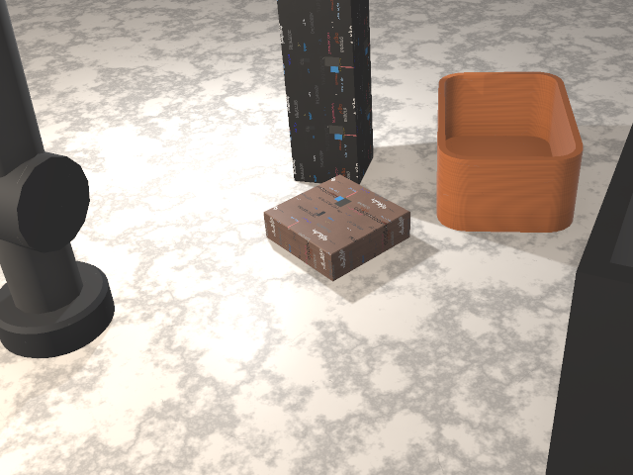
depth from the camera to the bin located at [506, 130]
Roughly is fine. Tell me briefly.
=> Roughly 36 in.
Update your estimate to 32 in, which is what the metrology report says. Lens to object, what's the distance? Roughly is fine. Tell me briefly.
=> Depth: 32 in.
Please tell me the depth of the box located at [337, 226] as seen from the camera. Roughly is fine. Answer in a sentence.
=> The depth is 26 in.
